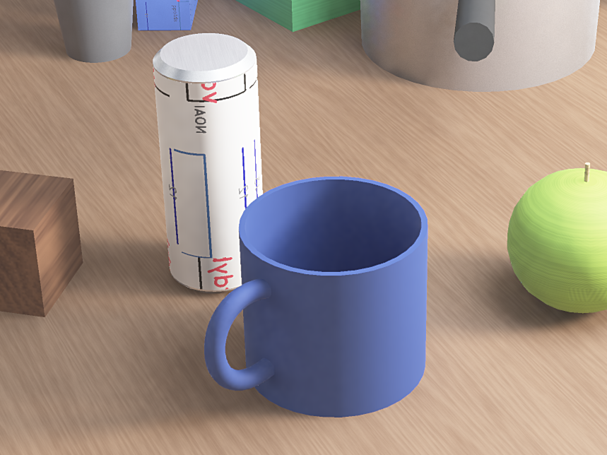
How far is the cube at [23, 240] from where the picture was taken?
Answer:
roughly 83.8 cm
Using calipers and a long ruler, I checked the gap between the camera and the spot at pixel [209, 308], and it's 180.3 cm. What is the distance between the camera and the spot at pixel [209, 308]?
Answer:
180.3 cm
